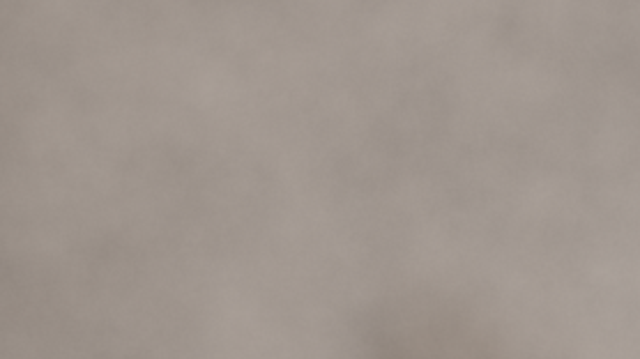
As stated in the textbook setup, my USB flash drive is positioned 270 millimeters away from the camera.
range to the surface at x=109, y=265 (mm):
317
